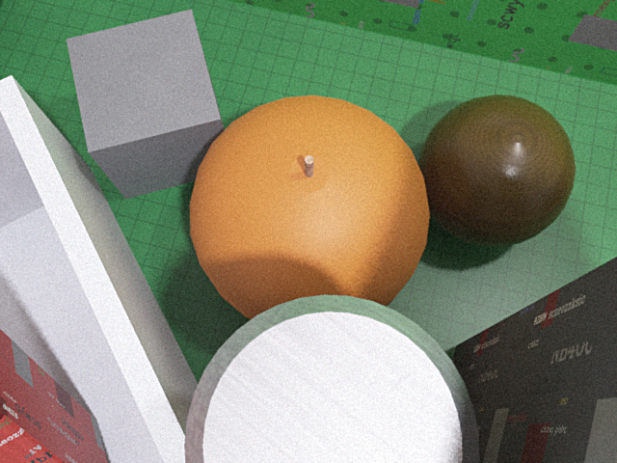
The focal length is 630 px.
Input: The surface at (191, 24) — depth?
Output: The scene depth at the surface at (191, 24) is 23.6 cm.
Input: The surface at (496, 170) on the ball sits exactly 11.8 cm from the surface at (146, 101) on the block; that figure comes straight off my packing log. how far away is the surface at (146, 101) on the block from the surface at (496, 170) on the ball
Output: A straight line from the surface at (496, 170) on the ball to the surface at (146, 101) on the block would be 11.8 cm long.
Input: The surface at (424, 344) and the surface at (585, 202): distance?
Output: Taking depth into account, the surface at (424, 344) and the surface at (585, 202) are 17 cm apart.
